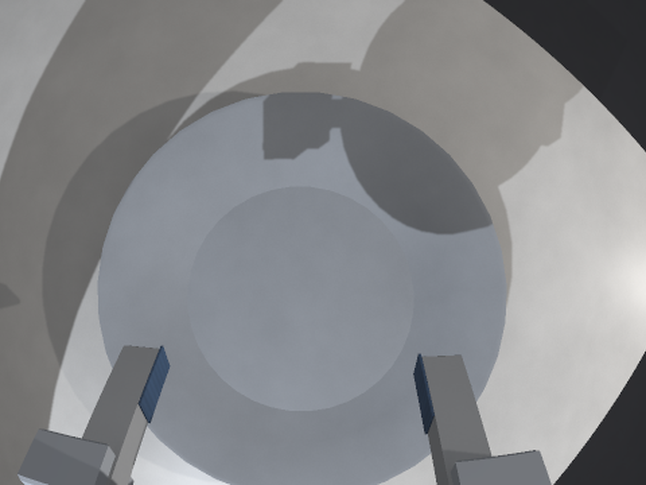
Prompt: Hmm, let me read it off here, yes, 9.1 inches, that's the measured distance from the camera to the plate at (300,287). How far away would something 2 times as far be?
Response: 18.2 inches

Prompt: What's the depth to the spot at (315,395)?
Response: 9 inches

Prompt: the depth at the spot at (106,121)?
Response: 9.3 inches

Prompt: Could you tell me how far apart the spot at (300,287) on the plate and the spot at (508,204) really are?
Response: 5.4 inches

